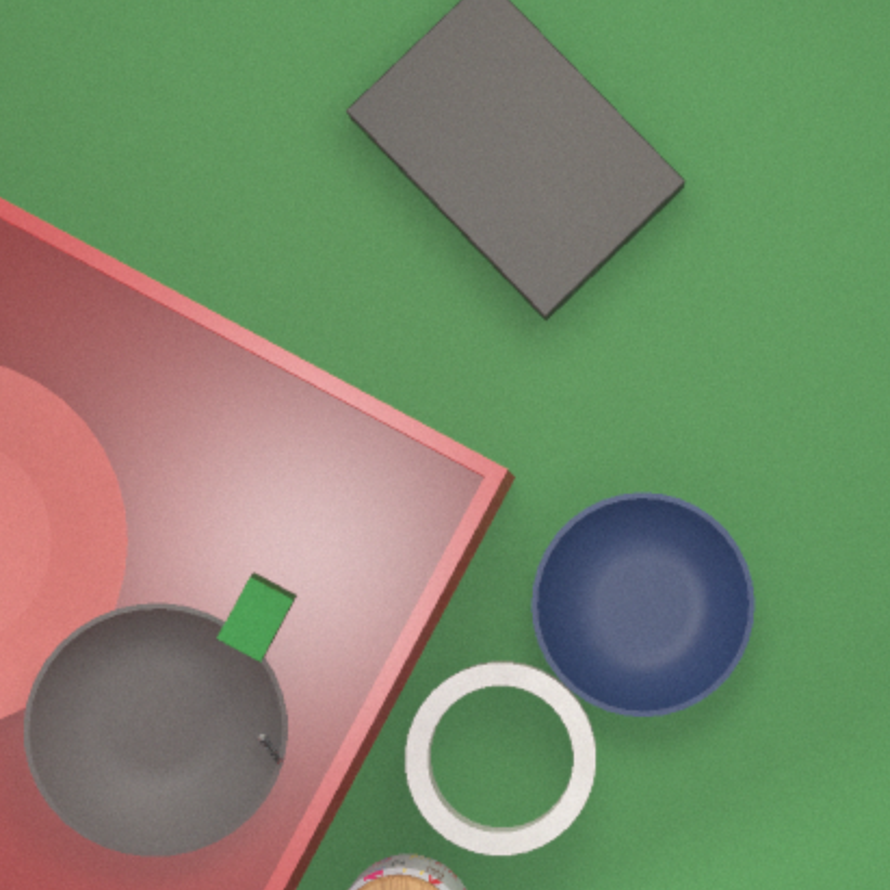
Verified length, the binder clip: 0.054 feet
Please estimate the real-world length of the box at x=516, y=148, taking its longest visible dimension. around 0.5 feet
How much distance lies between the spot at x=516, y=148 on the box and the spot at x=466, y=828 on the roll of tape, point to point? around 1.2 feet
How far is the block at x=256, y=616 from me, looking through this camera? around 7.9 feet
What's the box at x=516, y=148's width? around 0.3 feet
